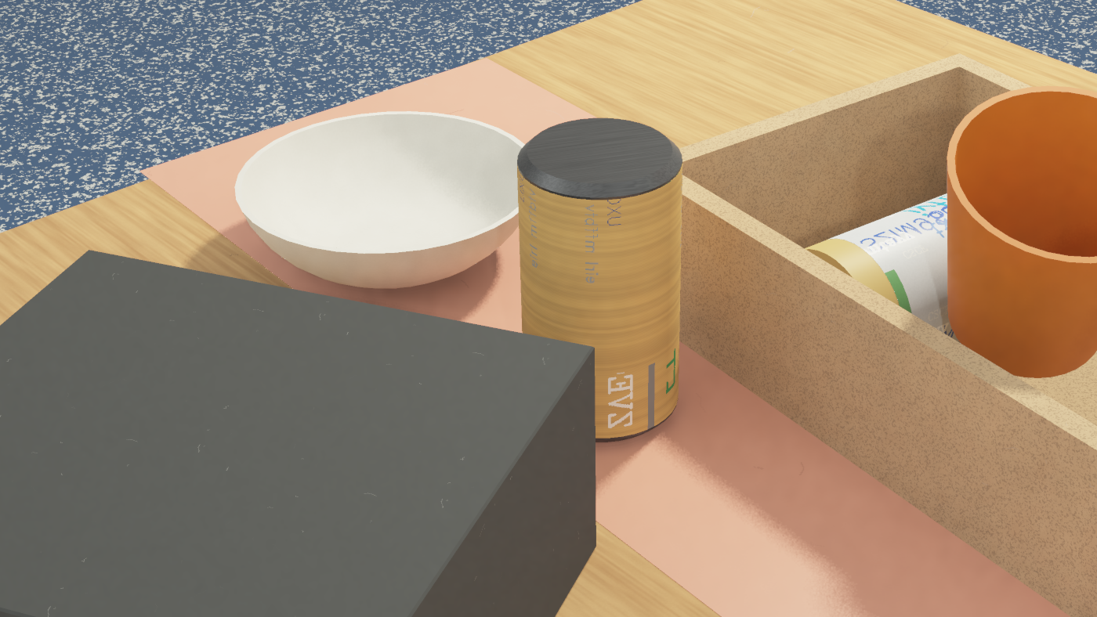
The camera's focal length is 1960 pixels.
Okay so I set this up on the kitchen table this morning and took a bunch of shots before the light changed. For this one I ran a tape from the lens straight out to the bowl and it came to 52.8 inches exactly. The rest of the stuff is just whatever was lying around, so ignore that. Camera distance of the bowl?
52.8 inches

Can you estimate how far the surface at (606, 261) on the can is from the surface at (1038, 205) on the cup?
9.9 inches

